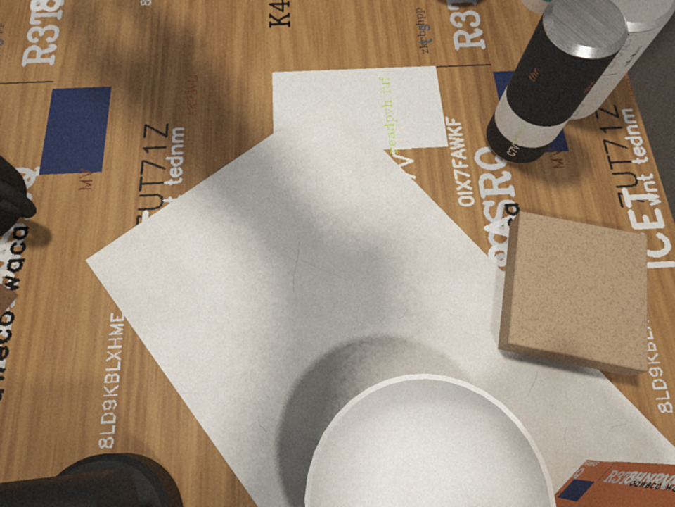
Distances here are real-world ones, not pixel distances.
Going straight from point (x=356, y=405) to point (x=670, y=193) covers 74 centimeters.
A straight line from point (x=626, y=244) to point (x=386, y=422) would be 22 centimeters long.
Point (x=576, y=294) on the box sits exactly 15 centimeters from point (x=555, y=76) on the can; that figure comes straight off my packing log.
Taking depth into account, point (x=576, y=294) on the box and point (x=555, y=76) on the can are 15 centimeters apart.
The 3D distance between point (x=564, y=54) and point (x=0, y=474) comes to 45 centimeters.
